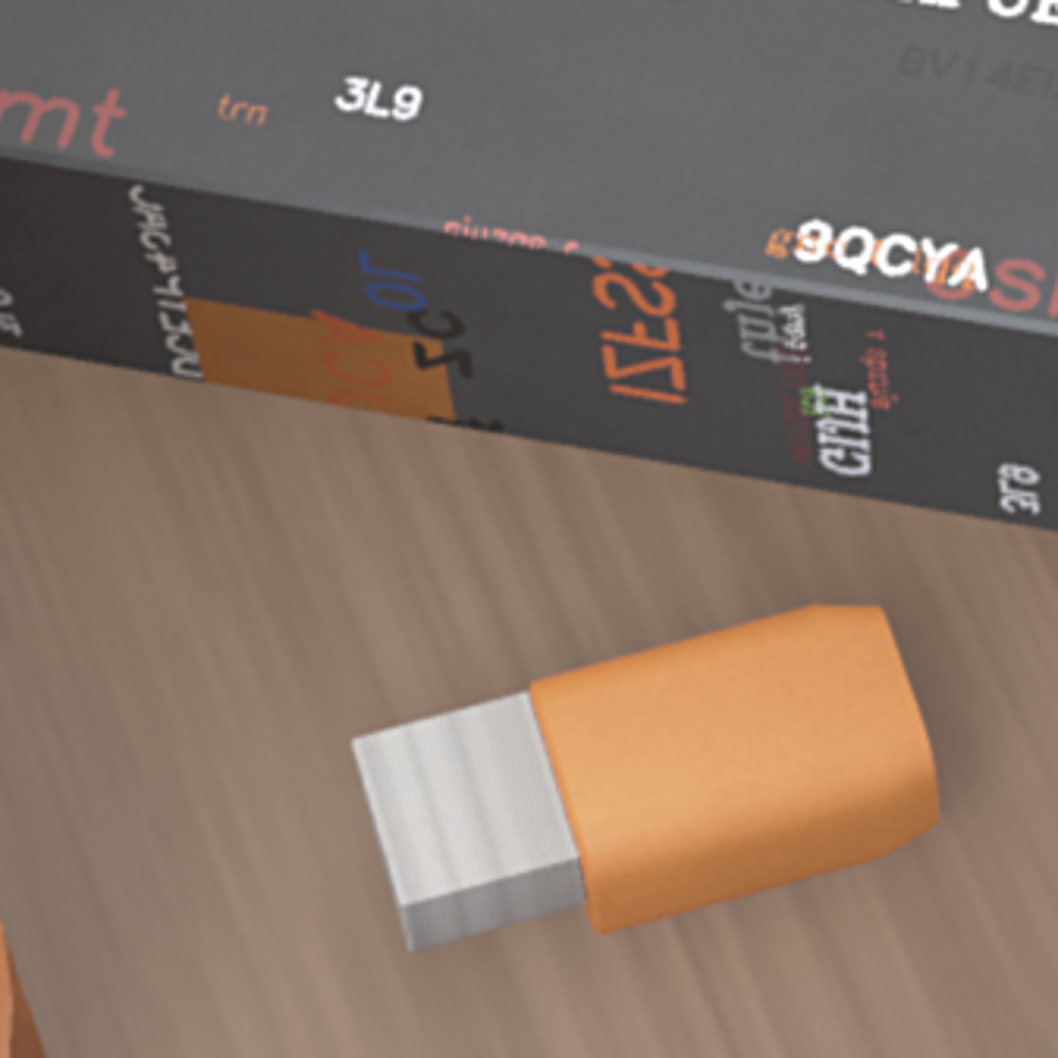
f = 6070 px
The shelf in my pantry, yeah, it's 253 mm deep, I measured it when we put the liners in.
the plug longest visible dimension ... 52 mm.
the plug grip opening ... 25 mm.
